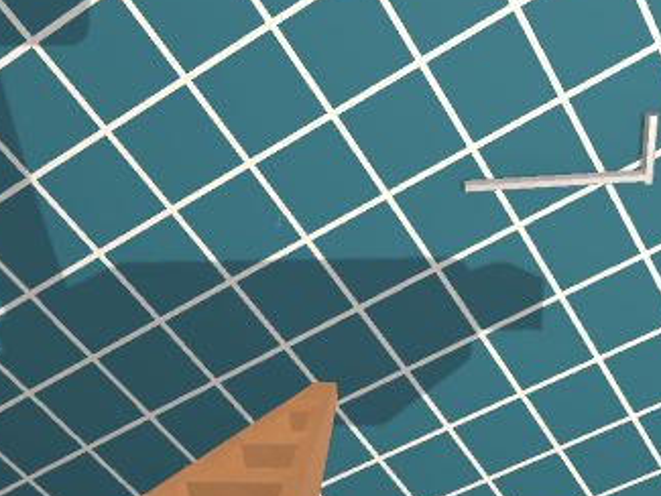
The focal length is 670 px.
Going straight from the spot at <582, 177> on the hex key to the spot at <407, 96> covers 6.7 cm.
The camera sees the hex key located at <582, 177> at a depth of 22.3 cm.
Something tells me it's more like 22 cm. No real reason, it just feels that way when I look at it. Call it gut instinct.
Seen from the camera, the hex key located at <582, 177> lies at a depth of 22.3 cm.
